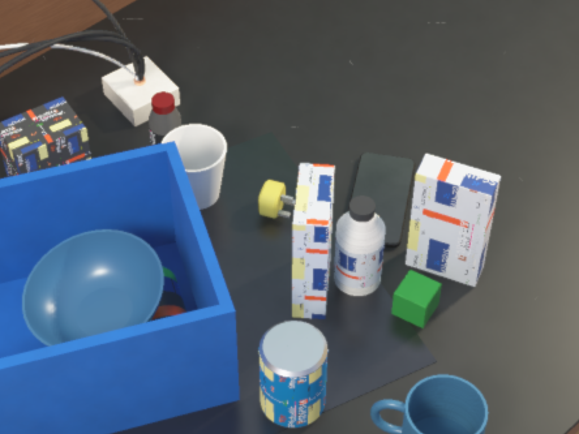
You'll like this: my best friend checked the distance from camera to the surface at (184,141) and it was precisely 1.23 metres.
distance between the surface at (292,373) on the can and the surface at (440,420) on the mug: 0.15 metres
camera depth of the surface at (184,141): 1.23 metres
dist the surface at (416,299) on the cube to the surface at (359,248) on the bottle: 0.07 metres
